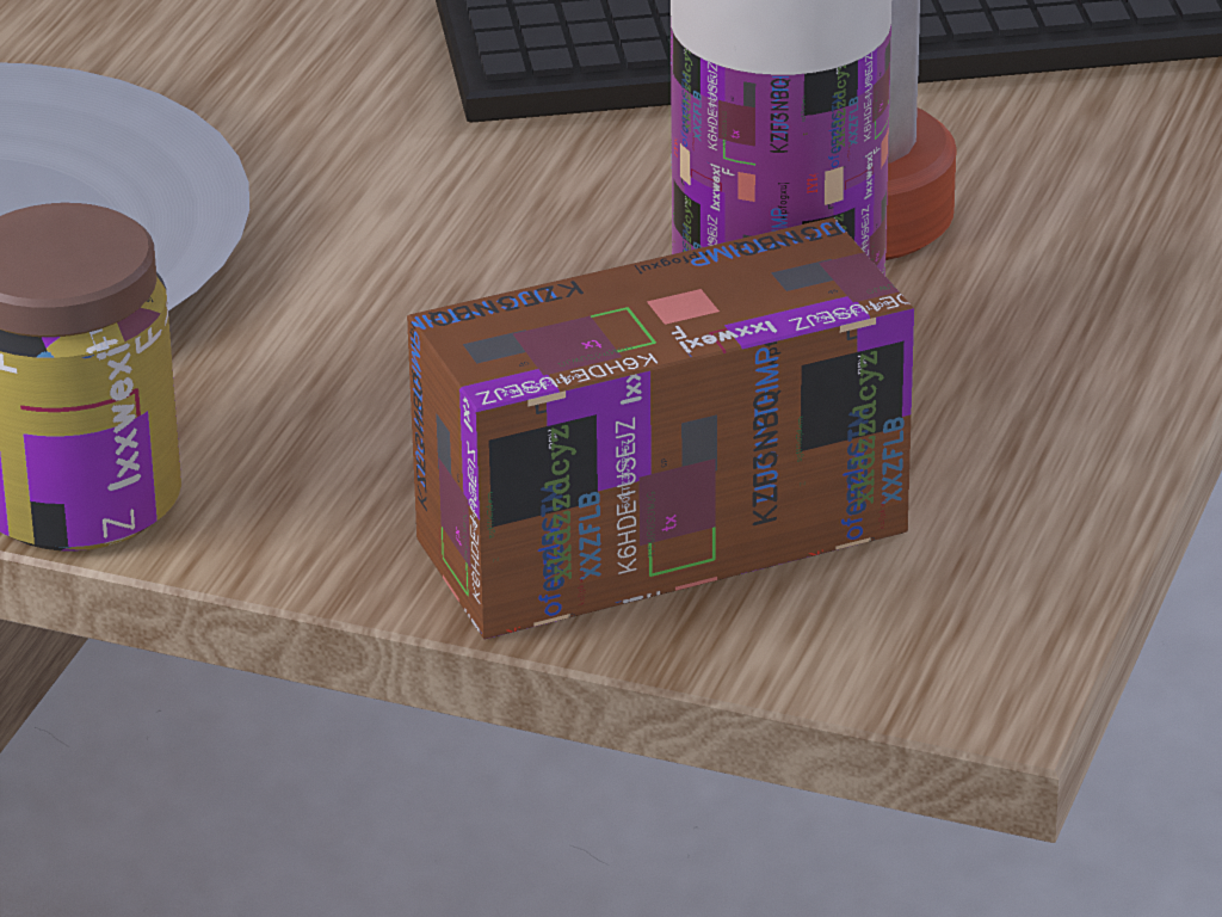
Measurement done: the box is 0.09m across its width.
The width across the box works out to 0.09m.
